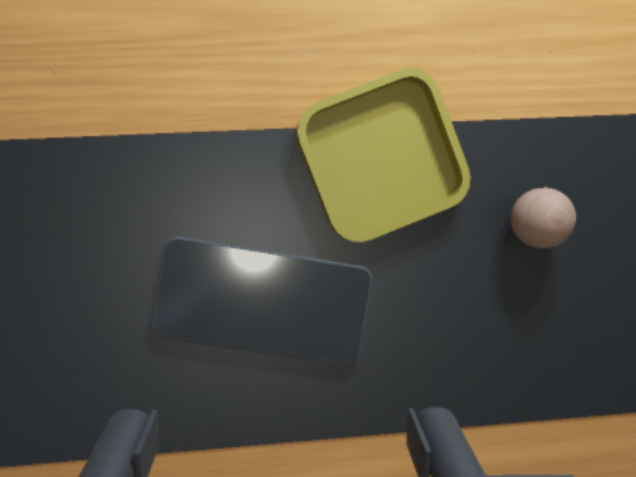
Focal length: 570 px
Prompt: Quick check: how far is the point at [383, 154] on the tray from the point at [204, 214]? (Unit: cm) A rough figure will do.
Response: 14 cm

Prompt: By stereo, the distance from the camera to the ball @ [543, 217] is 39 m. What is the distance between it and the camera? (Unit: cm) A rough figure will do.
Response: 39 m can't be right. It looks like about 39 cm.

